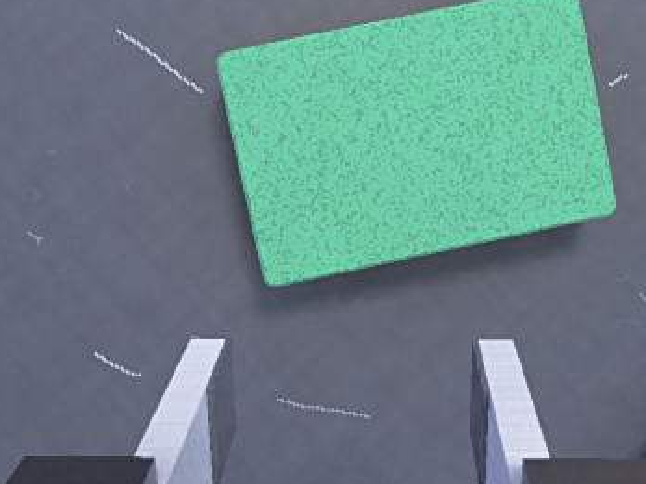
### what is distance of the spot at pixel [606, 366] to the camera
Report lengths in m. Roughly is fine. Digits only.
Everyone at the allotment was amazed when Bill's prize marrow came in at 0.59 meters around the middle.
0.29

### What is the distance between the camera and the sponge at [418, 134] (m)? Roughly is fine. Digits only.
0.25

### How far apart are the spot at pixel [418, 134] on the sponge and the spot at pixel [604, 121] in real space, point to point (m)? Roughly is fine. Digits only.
0.07

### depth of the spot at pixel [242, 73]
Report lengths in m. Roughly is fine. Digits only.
0.25

